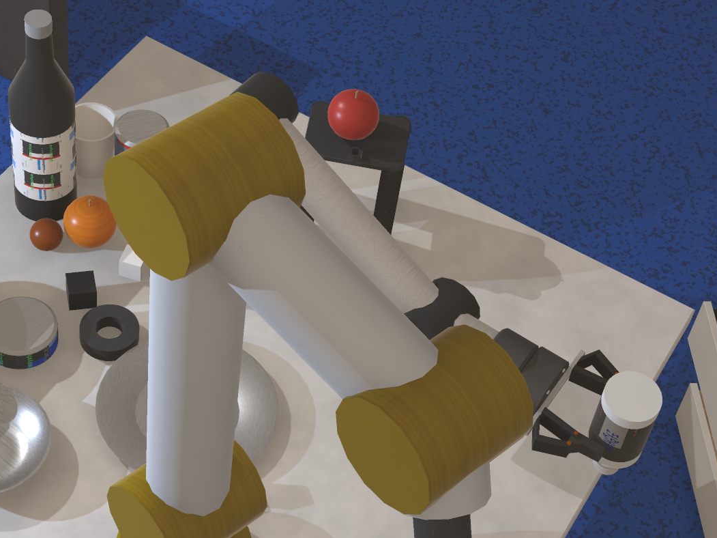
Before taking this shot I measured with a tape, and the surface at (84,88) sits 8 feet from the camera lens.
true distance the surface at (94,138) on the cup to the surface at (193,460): 2 feet
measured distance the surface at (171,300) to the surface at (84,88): 5 feet
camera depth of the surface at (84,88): 8 feet
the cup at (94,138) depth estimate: 5 feet
